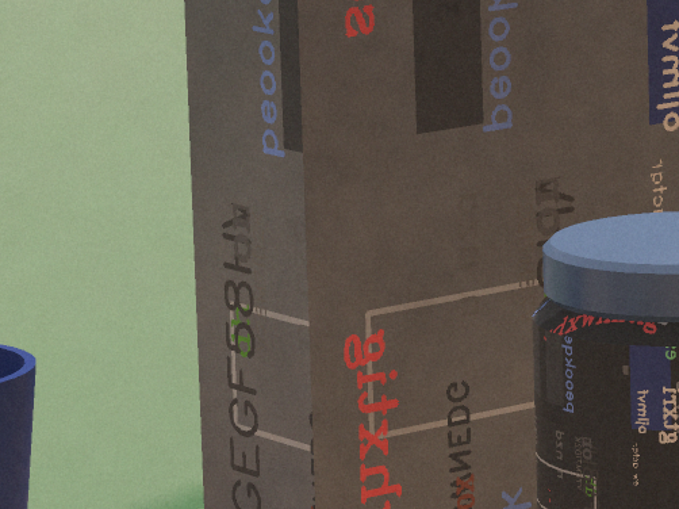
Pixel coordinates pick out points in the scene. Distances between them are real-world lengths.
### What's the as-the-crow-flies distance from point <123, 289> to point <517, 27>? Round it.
9 feet.

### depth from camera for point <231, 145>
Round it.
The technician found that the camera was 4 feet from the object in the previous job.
5 feet.

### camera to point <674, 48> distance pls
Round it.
5 feet.

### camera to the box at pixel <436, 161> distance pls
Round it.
5 feet.

